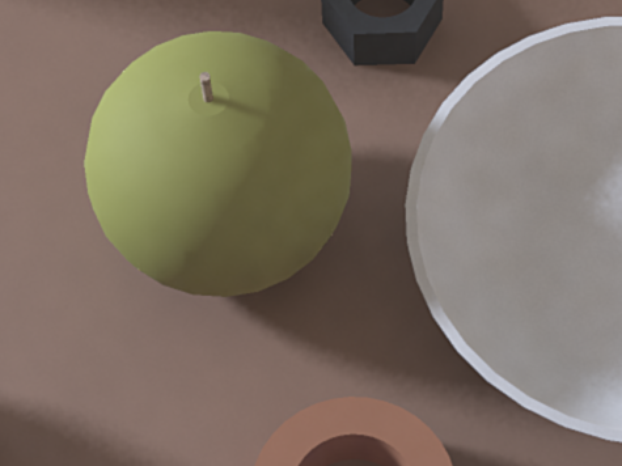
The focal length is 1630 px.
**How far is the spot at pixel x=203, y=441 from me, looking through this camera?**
Approximately 44 centimetres.

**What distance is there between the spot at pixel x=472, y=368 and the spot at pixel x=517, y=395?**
Approximately 3.5 centimetres.

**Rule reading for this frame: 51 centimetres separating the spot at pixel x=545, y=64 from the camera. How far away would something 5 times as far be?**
255 centimetres.

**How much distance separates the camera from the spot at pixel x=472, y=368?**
Approximately 48.8 centimetres.

